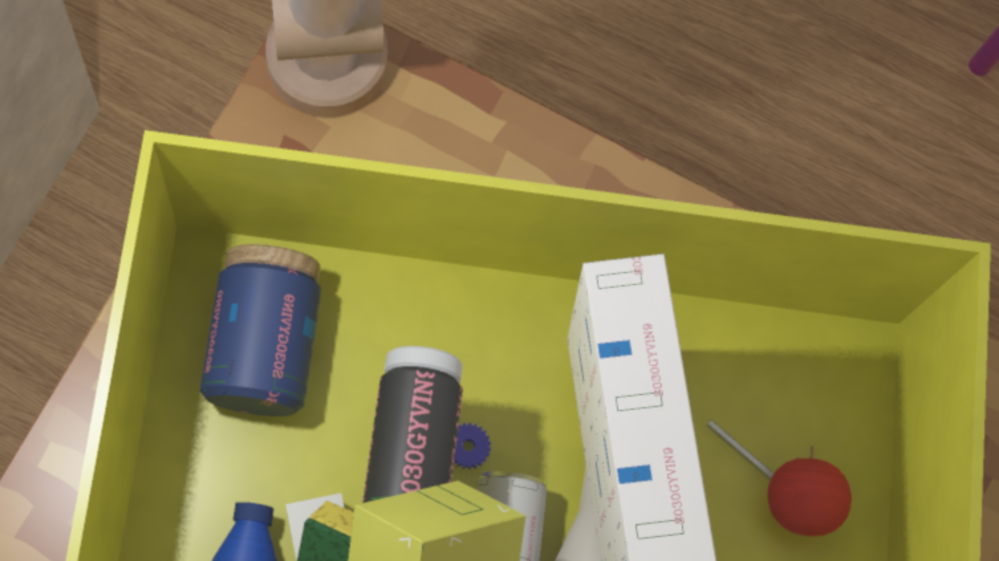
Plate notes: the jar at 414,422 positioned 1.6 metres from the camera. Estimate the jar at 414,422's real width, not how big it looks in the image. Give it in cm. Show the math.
Distance from the camera = 160.0 cm (as stated)
Endpoints: (375, 422), (456, 434)
Span in pixels = √((456 − 375)² + (434 − 422)²) = 82 px
Focal length ≈ 2010 px
Physical span = distance from the camera × span in pixels ÷ focal length = 160.0 × 82 ÷ 2010 = 6.5 cm
